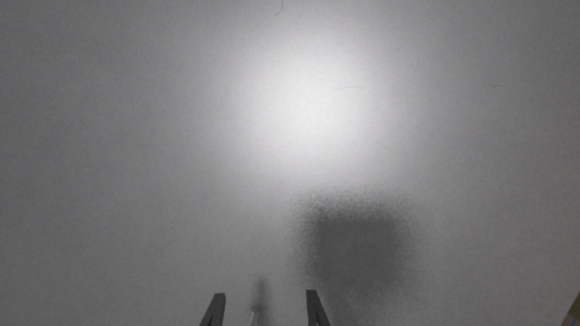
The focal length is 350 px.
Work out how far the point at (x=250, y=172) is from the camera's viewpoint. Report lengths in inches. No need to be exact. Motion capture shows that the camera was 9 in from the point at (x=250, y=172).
9 in
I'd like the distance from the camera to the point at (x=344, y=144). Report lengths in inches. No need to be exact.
9 in
